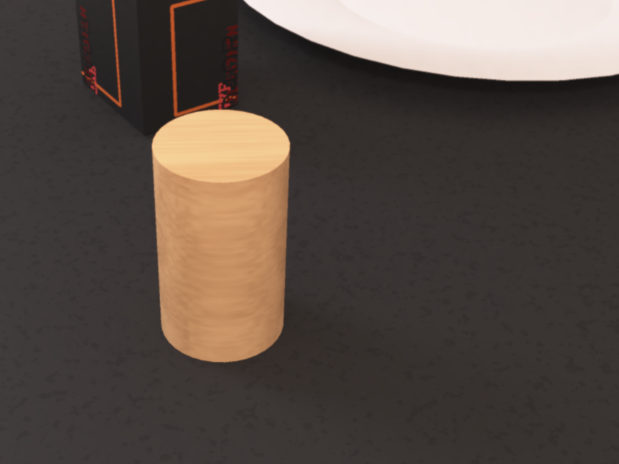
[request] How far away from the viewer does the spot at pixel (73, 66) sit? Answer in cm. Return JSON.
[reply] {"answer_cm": 41.3}
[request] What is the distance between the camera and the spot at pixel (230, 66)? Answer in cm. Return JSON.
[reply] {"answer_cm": 38.1}
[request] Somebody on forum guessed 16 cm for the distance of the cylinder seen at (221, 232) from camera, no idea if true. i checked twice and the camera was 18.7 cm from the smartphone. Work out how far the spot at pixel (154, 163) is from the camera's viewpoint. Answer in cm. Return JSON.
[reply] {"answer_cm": 26.2}
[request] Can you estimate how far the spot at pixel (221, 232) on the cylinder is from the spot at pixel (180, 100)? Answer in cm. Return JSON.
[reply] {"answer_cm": 12.6}
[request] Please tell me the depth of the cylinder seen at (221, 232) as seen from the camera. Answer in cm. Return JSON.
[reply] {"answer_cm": 26}
